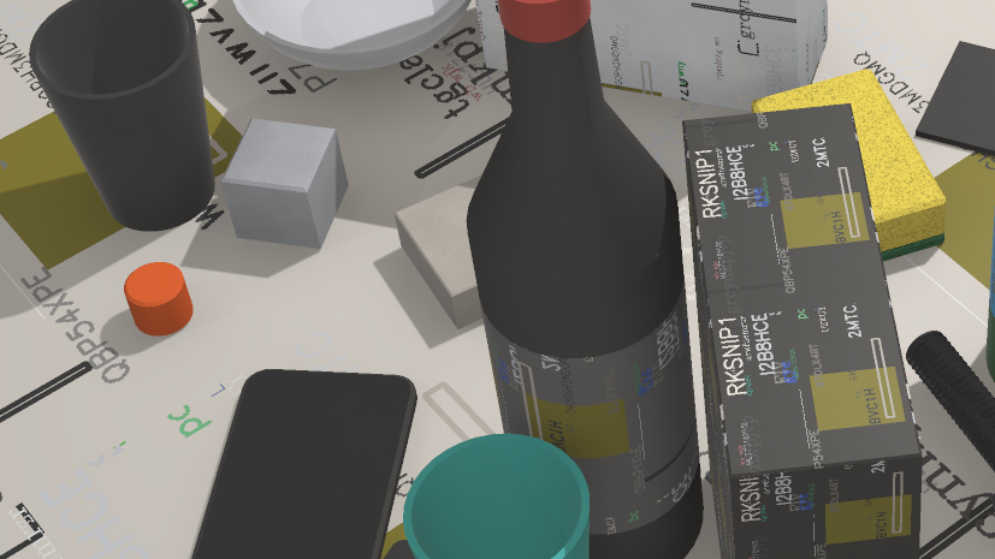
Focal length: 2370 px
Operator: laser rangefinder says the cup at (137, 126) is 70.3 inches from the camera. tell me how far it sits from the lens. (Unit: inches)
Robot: 70.3 inches
